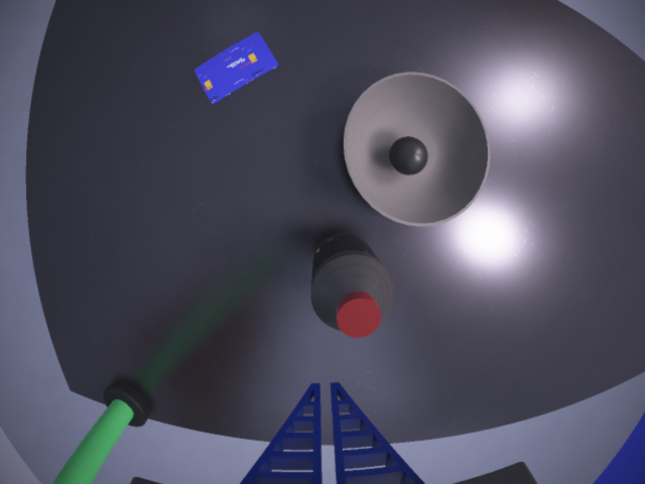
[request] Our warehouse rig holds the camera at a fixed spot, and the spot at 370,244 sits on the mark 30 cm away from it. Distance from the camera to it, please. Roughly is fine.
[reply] That's 30 cm.
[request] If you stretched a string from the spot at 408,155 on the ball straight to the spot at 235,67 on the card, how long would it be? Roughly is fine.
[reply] I get 20 cm.
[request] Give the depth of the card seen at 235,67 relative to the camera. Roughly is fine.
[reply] 26 cm from the camera.
